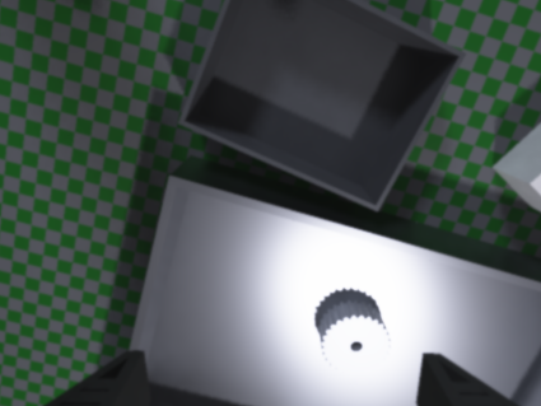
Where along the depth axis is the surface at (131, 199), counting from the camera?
0.244m
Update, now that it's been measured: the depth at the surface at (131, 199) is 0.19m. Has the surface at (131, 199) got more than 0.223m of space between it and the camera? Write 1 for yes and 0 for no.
0
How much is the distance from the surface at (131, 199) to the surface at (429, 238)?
0.14m
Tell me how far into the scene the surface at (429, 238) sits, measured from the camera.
0.17m
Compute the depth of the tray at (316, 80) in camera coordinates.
0.168m
